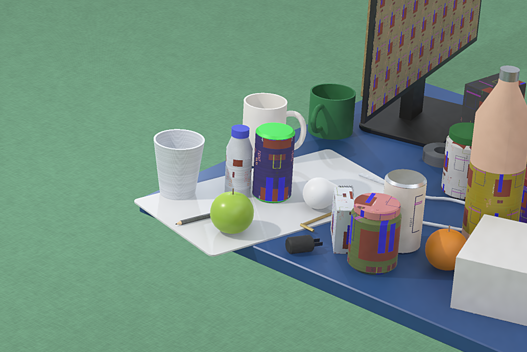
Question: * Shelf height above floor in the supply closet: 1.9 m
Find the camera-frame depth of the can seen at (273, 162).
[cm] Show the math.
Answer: Actual span ≈ 6.4 cm
Edges: (253, 161), (292, 163)
Span in the image = √((292 - 253)² + (163 - 161)²) = 39 px
Focal length ≈ 1500 px
Depth = focal length · actual span / span in the image = 1500 · 6.4 / 39 = 246.2 cm
